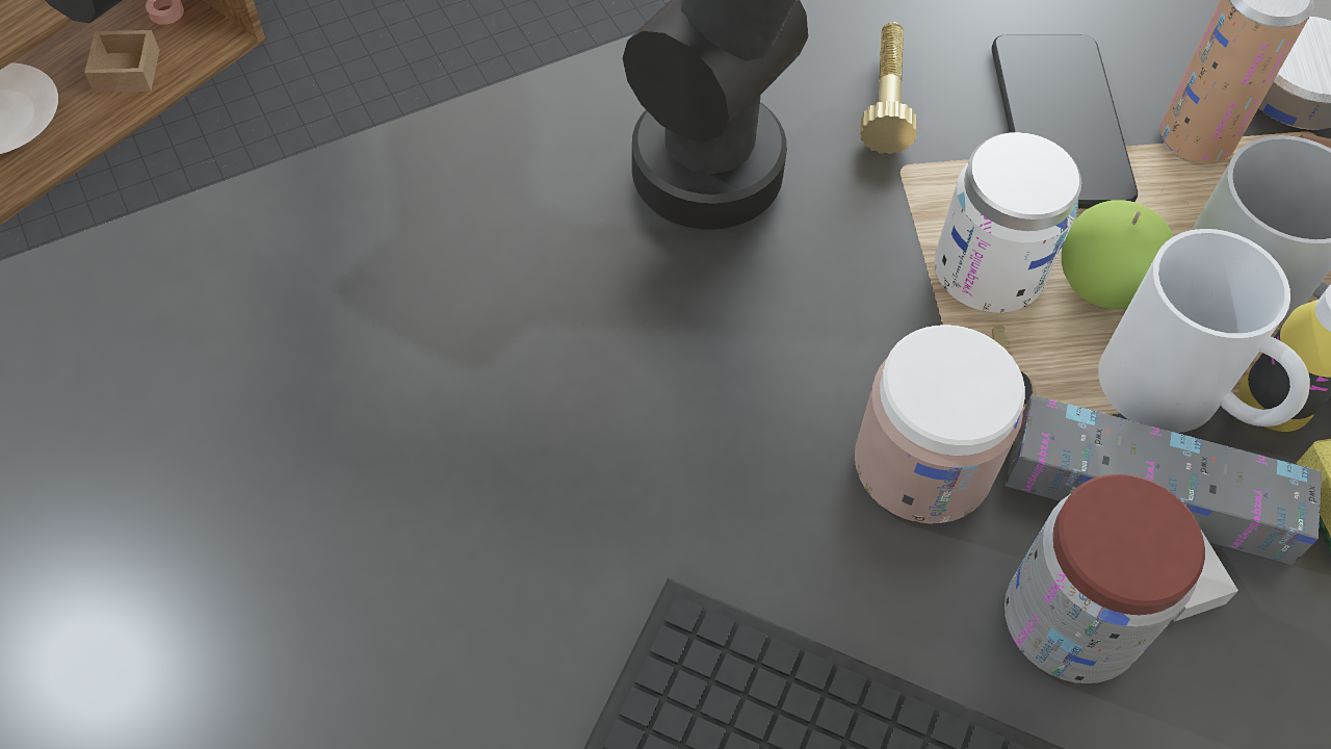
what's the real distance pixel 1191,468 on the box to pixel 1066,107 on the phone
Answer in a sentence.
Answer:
It comes to 305 millimeters.
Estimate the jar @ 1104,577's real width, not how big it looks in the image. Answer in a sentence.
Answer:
My estimate is 74 millimeters.
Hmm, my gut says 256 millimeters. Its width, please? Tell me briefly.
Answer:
Close to 74 millimeters.
